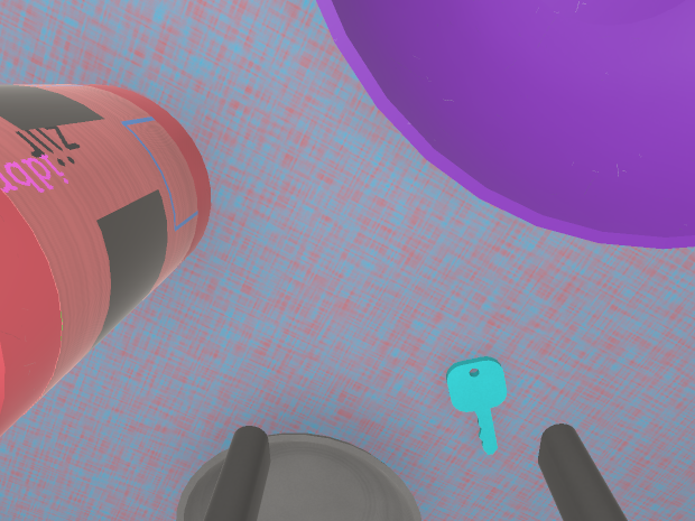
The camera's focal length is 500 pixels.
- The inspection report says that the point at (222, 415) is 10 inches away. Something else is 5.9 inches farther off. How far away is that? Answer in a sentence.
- That would be 15.9 inches.
